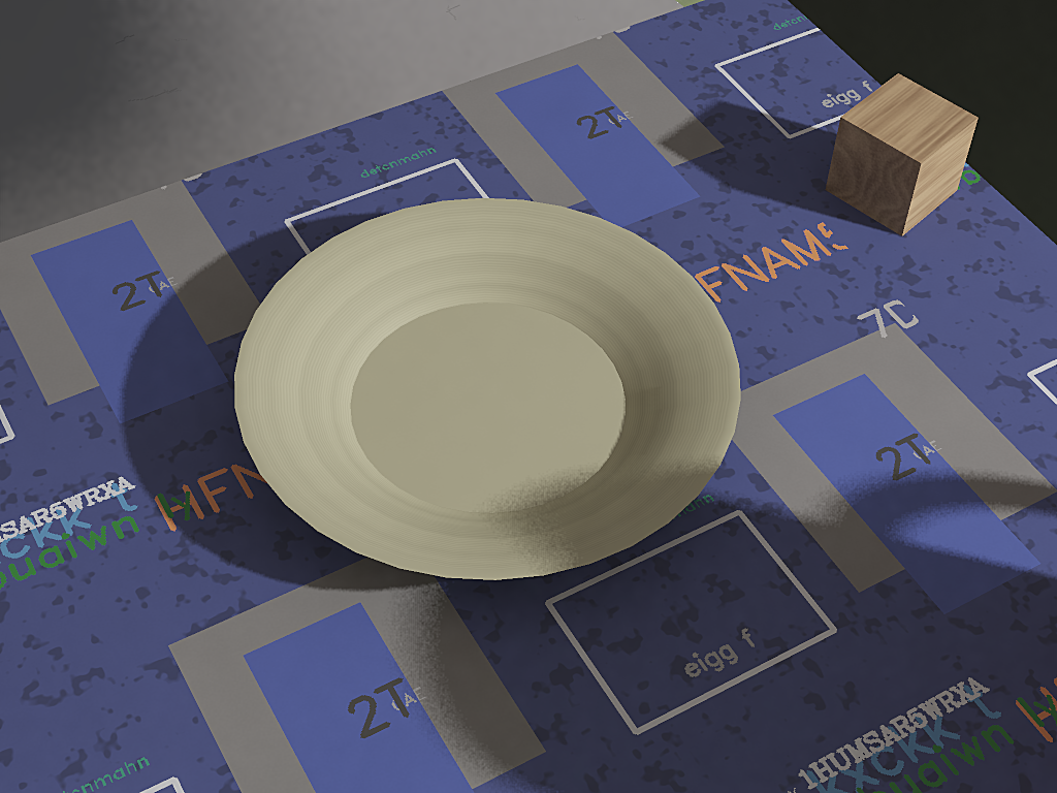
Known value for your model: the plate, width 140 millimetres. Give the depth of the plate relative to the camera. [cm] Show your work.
Physical size ≈ 14.0 cm (given)
Opposite edges: (234, 389), (739, 389)
Size in pixels = 739 − 234 = 505 px
Focal length ≈ 1640 px
Depth = focal length × physical size ÷ size in pixels = 1640 × 14.0 ÷ 505 = 45.5 cm
